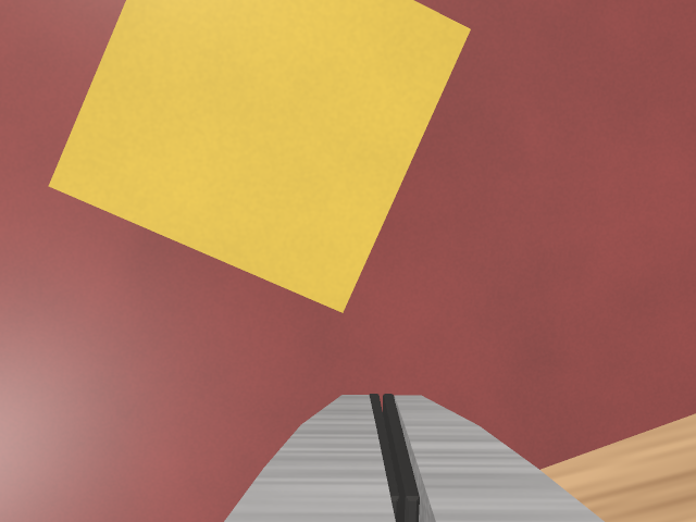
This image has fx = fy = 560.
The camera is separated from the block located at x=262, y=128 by 80mm.
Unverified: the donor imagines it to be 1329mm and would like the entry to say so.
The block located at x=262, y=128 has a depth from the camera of 80mm.
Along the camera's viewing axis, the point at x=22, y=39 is 116mm out.
